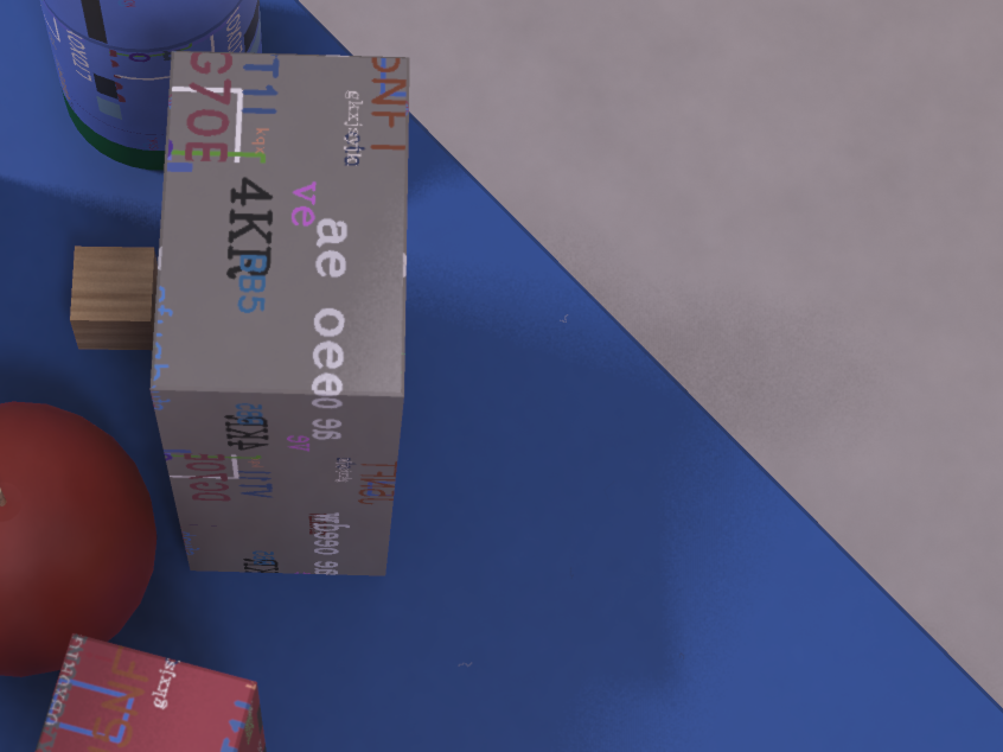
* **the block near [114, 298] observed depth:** 66.6cm
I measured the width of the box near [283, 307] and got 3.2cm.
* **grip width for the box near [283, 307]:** 3.2cm
